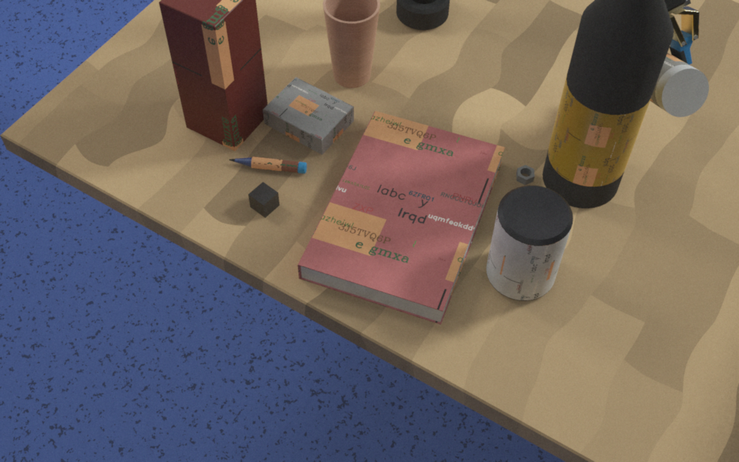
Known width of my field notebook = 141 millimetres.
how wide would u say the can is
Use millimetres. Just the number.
71
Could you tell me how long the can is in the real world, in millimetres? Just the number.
125
